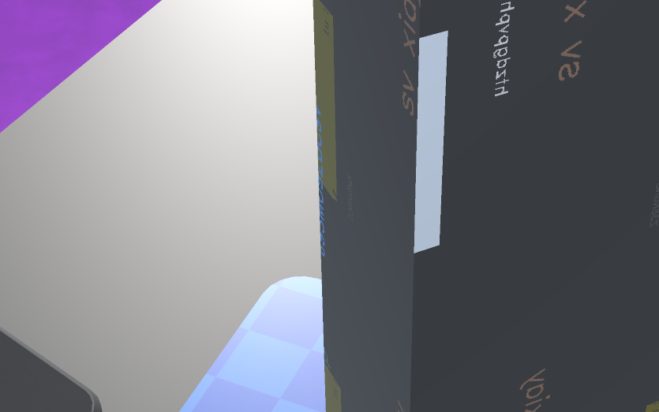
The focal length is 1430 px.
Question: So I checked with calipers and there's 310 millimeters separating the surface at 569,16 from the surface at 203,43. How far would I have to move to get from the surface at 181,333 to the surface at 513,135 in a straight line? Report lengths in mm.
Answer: 195

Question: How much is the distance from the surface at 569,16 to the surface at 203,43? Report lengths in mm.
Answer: 310

